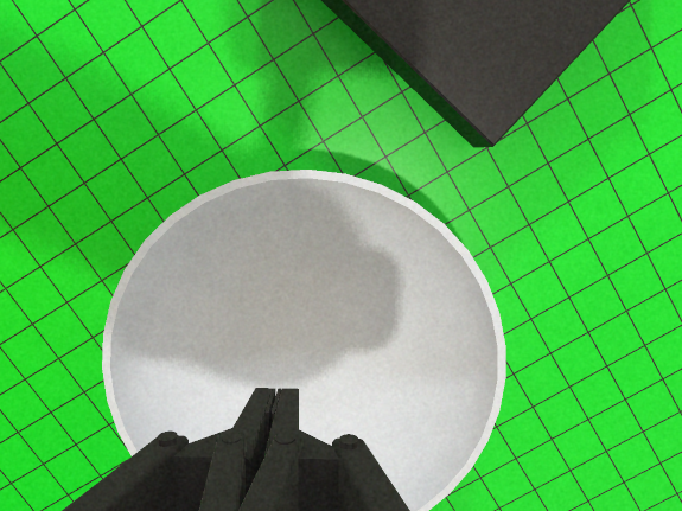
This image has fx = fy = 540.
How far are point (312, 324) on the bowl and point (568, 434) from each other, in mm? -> 131 mm
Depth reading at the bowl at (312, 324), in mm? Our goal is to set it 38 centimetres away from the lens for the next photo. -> 237 mm
